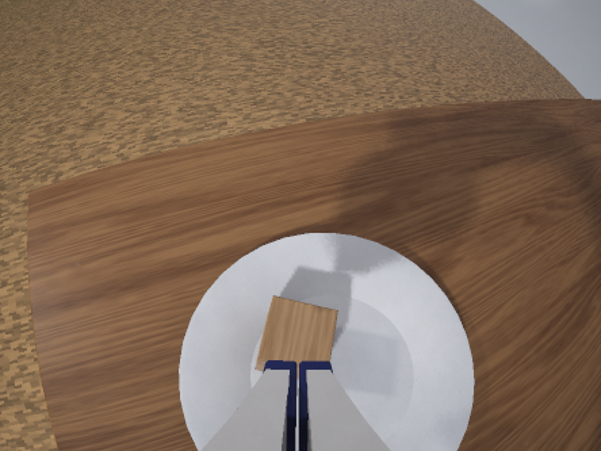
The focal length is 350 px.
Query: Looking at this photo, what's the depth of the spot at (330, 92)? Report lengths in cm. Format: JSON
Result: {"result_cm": 188.3}
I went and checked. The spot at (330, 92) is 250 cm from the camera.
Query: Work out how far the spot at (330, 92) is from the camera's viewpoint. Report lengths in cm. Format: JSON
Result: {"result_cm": 250}
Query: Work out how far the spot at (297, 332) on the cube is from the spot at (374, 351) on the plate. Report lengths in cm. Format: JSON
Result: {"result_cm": 8.7}
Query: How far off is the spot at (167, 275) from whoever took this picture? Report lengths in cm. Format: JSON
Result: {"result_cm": 27.8}
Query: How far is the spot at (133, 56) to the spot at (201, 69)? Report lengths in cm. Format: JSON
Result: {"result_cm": 64.6}
